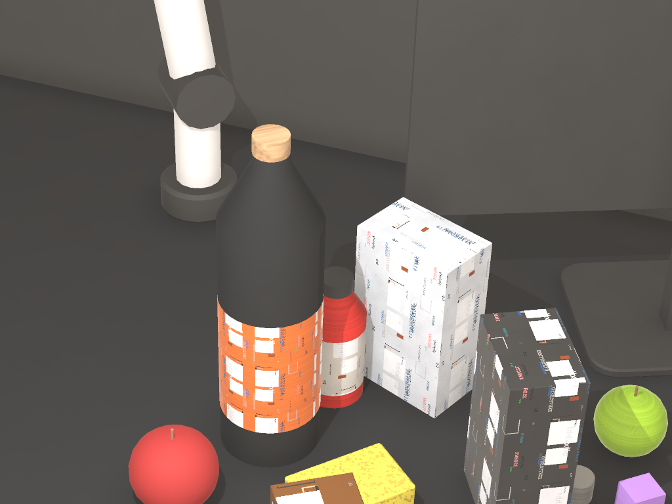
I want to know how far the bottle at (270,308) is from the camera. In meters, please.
1.233
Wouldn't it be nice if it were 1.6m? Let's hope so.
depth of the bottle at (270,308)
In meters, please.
1.233
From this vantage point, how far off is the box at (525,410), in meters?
1.18
